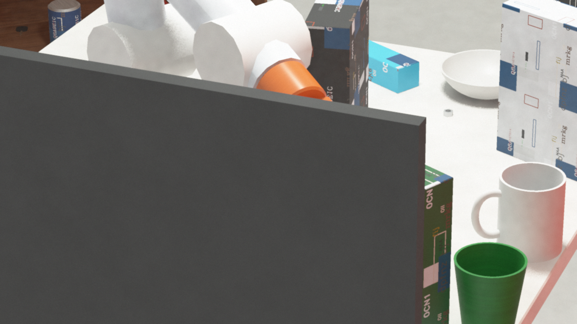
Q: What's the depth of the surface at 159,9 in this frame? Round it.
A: 2.6 metres.
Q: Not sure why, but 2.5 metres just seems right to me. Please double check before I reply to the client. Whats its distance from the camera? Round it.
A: 2.6 metres.
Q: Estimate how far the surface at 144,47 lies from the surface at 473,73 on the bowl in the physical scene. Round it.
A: 0.6 metres.
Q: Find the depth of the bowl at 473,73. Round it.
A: 2.9 metres.
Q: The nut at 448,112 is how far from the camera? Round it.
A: 2.8 metres.
